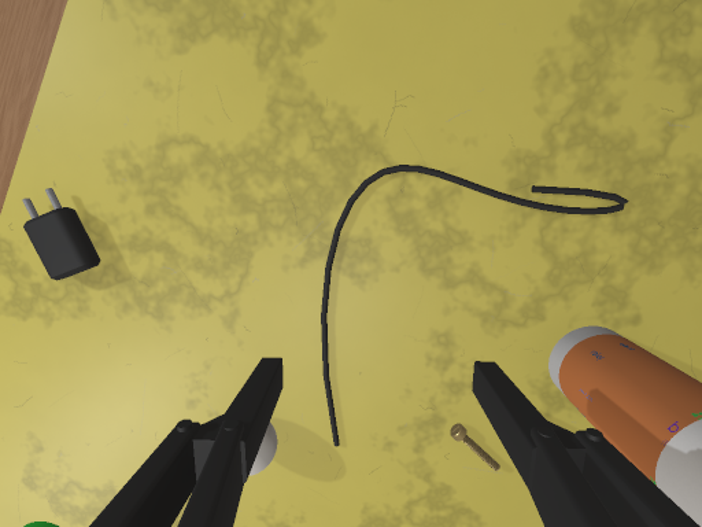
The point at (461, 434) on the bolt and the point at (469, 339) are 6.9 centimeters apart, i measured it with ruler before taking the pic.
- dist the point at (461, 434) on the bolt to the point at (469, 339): 6.9 centimeters
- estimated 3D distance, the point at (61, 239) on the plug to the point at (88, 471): 19.9 centimeters
